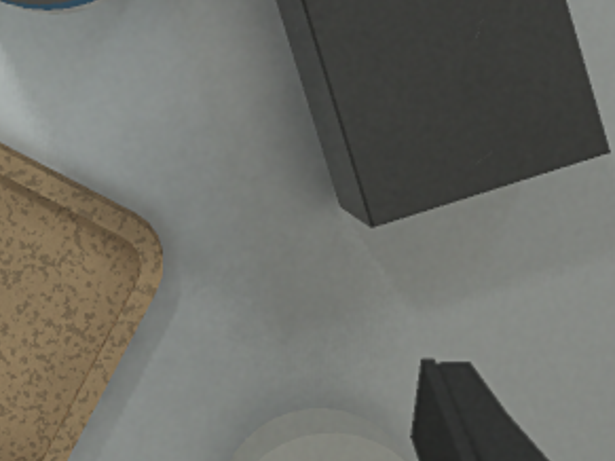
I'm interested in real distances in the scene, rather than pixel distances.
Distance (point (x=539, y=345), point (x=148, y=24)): 15 cm
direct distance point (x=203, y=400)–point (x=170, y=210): 6 cm
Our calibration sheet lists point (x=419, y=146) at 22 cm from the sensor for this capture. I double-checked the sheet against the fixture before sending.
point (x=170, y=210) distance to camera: 25 cm
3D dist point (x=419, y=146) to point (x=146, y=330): 10 cm
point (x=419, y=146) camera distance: 22 cm
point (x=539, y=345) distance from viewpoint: 28 cm
